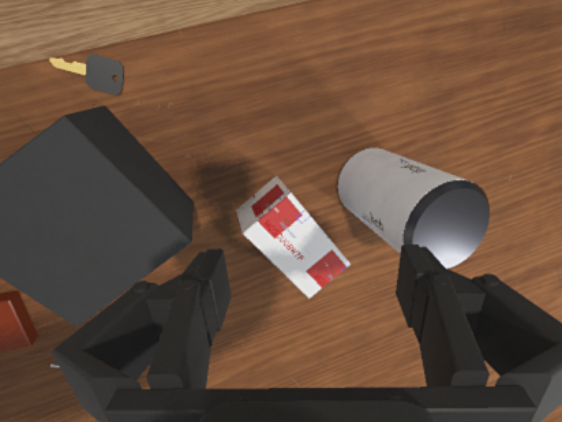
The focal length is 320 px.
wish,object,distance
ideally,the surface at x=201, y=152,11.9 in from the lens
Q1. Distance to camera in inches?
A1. 10.8 in.

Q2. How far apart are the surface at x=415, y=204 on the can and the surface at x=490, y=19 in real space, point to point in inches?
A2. 8.4 in.

